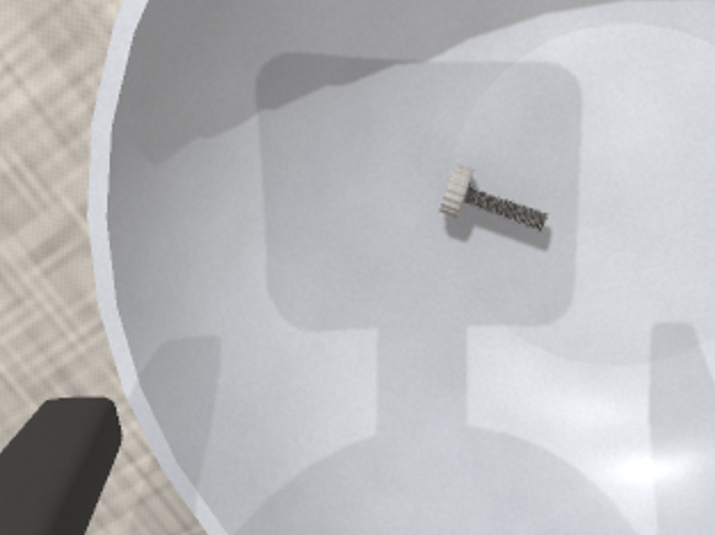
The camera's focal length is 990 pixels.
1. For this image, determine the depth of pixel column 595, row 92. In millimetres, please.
183 mm
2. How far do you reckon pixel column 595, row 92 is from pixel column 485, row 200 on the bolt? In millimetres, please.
28 mm
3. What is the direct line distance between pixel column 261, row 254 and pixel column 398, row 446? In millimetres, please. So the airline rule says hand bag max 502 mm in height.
46 mm
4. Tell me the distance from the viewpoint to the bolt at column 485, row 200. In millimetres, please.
186 mm
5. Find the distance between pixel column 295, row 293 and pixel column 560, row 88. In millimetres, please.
62 mm
